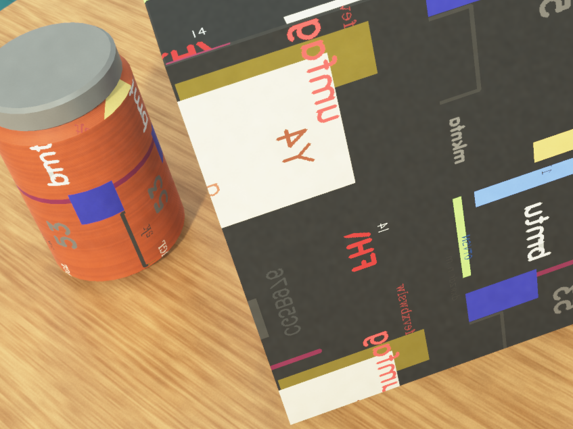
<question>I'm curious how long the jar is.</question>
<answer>approx. 142 millimeters</answer>
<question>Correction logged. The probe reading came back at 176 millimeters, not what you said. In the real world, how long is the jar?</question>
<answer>176 millimeters</answer>
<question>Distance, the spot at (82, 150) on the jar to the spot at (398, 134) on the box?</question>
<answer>approx. 234 millimeters</answer>
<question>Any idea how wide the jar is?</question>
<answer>approx. 95 millimeters</answer>
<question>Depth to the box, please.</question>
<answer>approx. 500 millimeters</answer>
